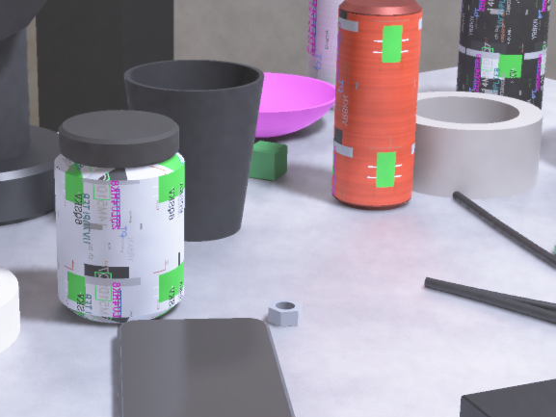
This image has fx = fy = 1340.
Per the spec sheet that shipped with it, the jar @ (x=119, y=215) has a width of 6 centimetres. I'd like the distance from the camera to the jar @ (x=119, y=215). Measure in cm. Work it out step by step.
Real span ≈ 6.0 cm, as given
Endpoints: (56, 216), (183, 216)
Apparent span = 183 - 56 = 127 px
Depth = focal length · real span / apparent span = 1340 · 6.0 / 127 = 63.3 cm
